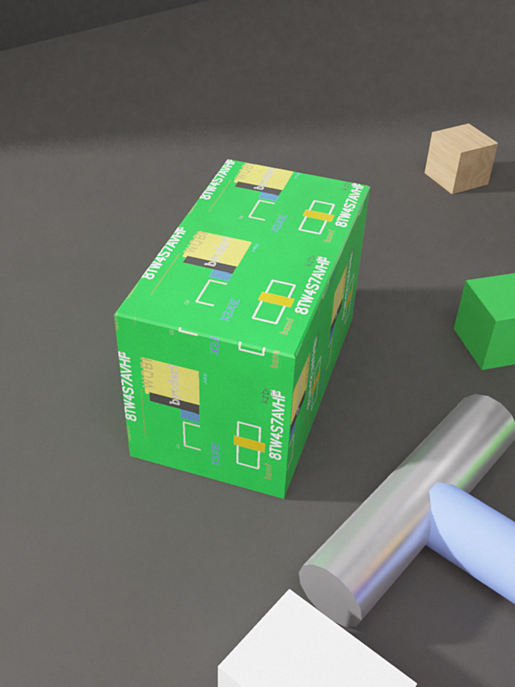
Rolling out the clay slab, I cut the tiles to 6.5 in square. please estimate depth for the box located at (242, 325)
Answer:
11.3 in
